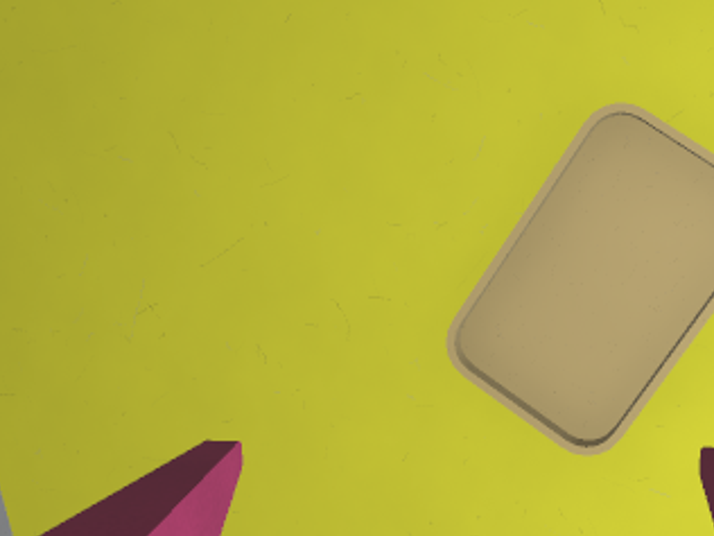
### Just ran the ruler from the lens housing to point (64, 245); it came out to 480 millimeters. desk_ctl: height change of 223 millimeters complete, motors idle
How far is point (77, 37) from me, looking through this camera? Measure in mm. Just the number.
467

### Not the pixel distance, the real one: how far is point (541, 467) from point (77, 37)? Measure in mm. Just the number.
334

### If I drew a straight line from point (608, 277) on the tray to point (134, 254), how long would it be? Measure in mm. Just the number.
254

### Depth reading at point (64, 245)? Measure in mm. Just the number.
480

